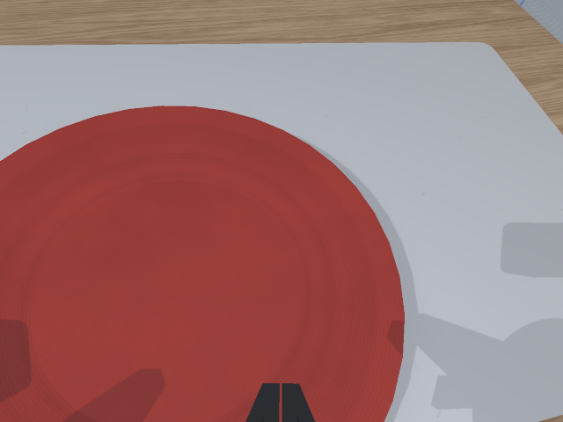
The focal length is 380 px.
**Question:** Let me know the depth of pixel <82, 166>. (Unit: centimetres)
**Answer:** approximately 22 cm

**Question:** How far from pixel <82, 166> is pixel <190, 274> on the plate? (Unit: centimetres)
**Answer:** approximately 9.2 cm

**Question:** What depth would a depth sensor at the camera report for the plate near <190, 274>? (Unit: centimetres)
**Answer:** approximately 20.1 cm

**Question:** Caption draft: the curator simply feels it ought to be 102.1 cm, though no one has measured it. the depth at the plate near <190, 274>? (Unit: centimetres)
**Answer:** approximately 20.1 cm

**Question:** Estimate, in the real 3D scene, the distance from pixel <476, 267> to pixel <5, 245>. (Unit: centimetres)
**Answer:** approximately 26.3 cm

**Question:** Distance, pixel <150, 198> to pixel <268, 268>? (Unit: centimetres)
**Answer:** approximately 8.2 cm

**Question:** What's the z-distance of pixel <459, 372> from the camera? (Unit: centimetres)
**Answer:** approximately 19.6 cm

